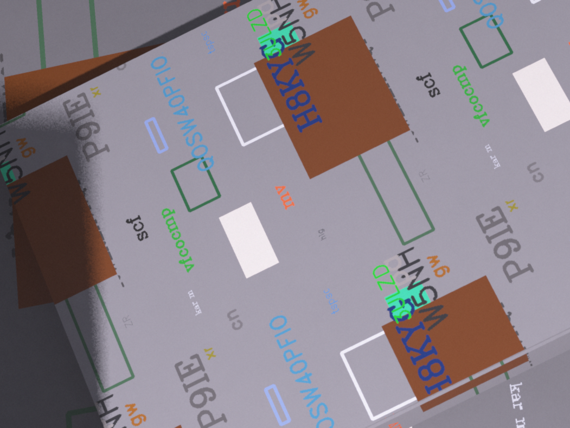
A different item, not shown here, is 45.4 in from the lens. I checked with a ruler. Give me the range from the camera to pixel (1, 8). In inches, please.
28.9 in
